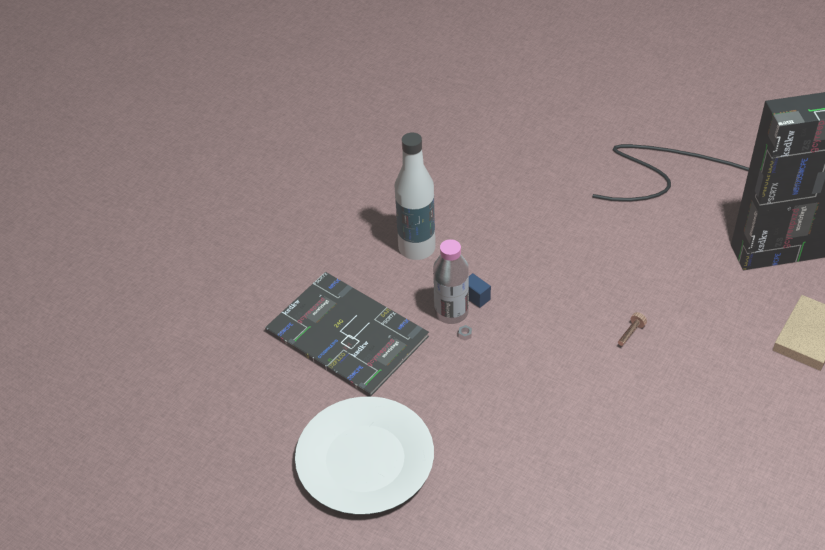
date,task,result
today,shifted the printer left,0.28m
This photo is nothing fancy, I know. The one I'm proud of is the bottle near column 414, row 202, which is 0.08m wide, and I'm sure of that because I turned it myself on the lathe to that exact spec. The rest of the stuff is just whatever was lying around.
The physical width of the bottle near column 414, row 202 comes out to 0.08m.
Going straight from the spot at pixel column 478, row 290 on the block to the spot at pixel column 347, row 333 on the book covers 0.28m.
